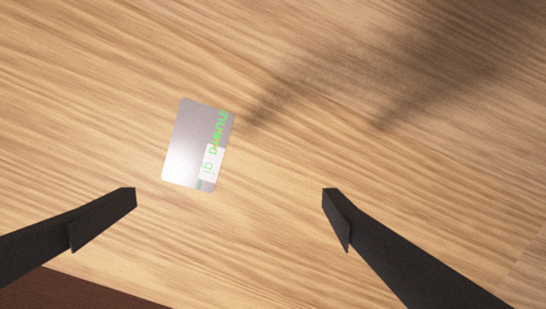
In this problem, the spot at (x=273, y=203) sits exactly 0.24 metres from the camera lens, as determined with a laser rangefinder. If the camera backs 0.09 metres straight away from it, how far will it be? 0.33 metres
